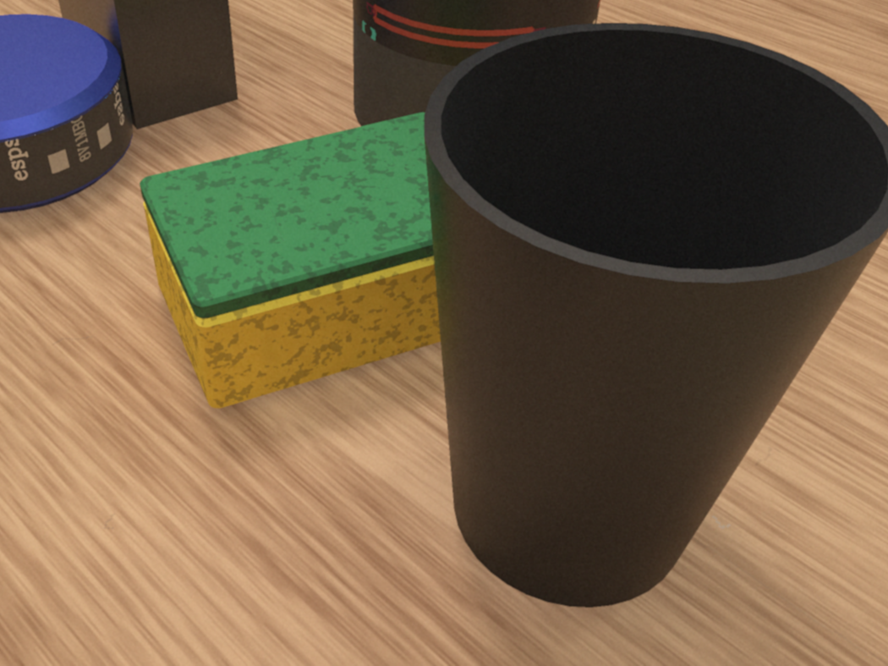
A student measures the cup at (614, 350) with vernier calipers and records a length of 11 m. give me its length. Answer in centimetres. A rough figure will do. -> It looks closer to 11 cm, so I'd double-check that 11 m.
